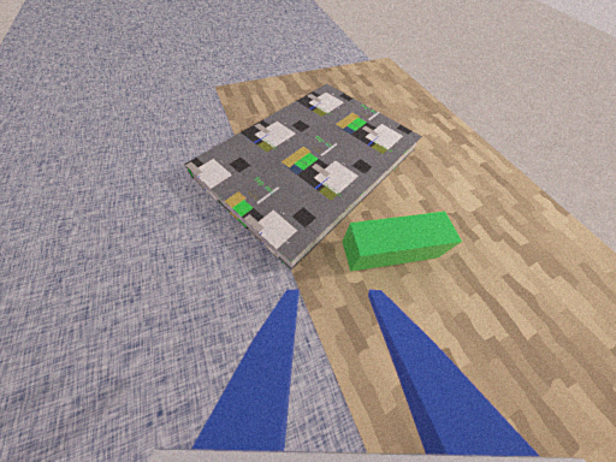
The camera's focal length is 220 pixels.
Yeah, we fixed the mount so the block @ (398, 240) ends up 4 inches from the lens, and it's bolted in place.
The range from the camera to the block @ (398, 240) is 4 inches.
